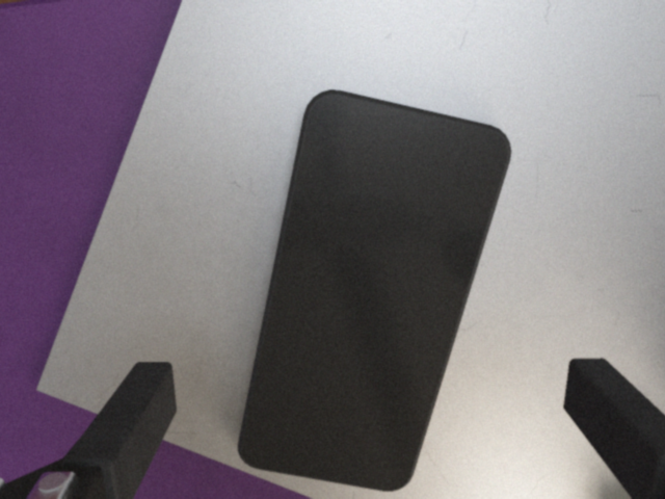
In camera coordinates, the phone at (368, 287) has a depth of 7.4 in.
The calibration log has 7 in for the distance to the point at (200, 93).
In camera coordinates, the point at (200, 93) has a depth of 7 in.
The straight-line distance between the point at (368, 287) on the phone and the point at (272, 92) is 3.1 in.
